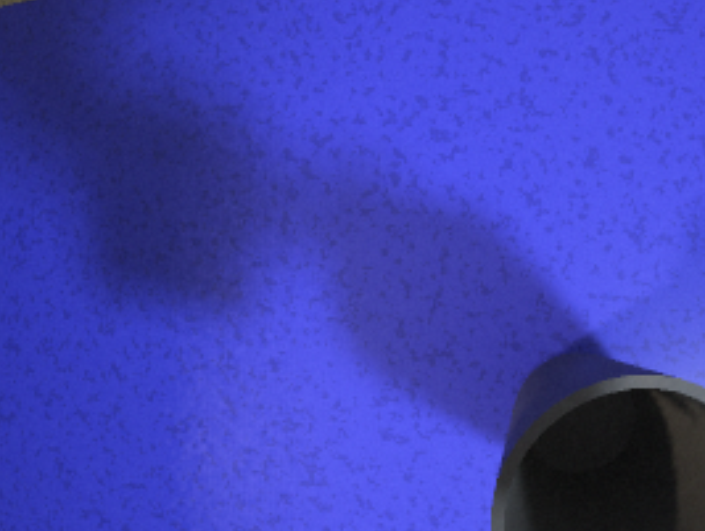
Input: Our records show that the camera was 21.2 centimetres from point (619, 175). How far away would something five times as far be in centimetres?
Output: 106cm
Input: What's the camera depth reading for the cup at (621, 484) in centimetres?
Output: 19.3cm
